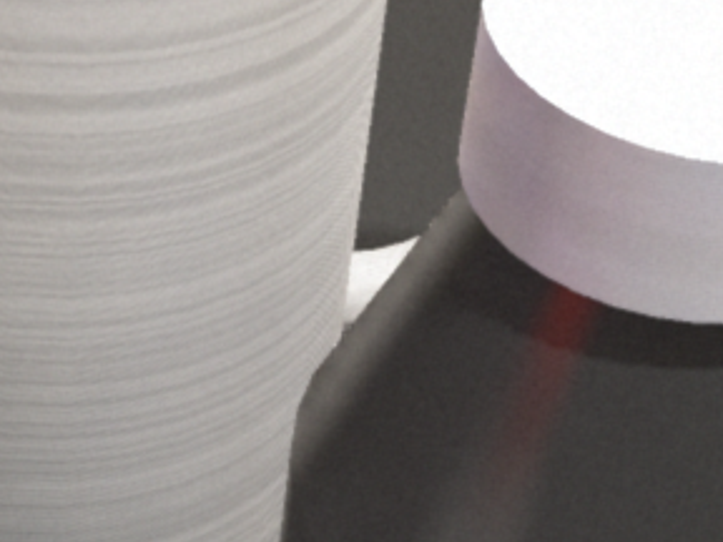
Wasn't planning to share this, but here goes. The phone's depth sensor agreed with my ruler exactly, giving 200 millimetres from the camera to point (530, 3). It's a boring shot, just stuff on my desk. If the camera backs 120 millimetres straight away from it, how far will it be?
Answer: Going by the figure you gave, it's 320 millimetres.
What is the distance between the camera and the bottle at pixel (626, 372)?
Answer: The camera is 201 millimetres from the bottle at pixel (626, 372).
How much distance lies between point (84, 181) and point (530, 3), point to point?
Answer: Straight line: 97 millimetres.
